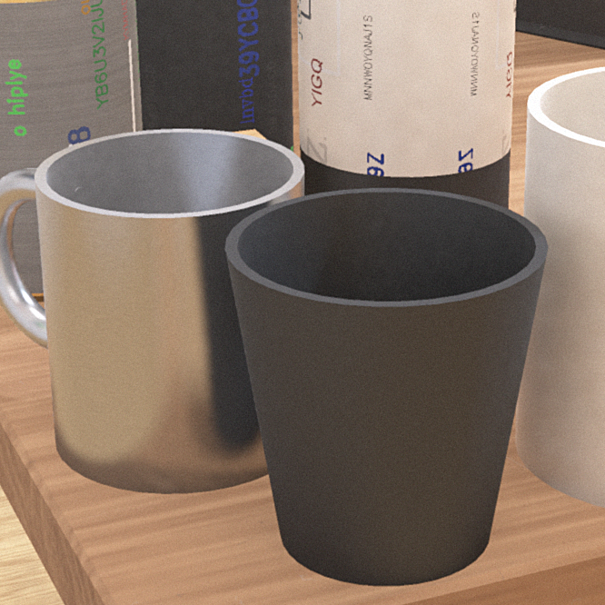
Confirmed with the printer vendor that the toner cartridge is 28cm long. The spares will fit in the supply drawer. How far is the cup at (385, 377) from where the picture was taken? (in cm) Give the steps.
Physical span ≈ 6.8 cm
Opposite edges: (246, 357), (514, 410)
Span in pixels = √((514 - 246)² + (410 - 357)²) = 273 px
Focal length ≈ 1860 px
Depth = focal length · physical span / span in pixels = 1860 · 6.8 / 273 = 46.3 cm
